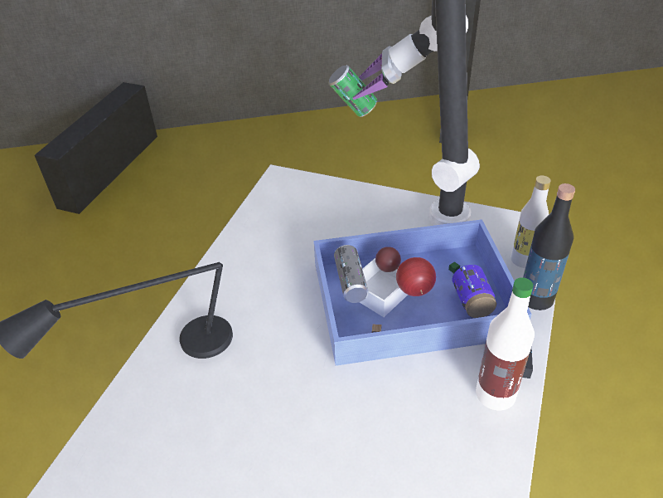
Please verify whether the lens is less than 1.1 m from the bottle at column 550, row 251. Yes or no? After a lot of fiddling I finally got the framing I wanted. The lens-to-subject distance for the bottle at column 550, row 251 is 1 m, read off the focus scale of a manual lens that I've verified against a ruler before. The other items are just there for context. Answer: yes
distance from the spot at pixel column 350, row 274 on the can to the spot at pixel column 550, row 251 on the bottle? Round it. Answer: I get 0.3 m.
